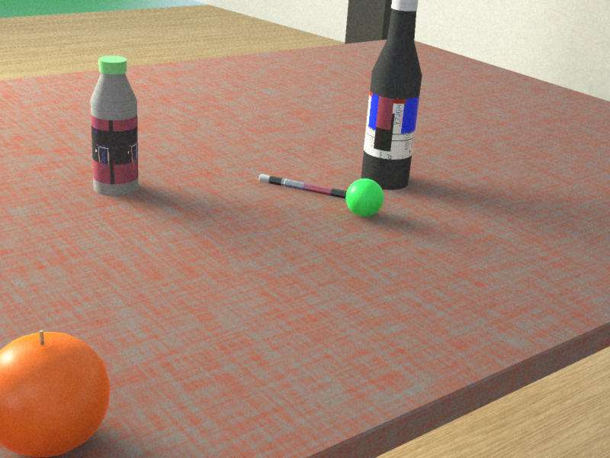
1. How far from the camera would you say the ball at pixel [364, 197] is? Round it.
Looks like 95 centimetres.
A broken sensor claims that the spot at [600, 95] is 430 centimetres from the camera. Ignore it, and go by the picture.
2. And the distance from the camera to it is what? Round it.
Somewhere near 398 centimetres.
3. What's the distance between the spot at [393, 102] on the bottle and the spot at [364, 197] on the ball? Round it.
Just about 13 centimetres.
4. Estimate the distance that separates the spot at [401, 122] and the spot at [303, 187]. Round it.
Close to 14 centimetres.
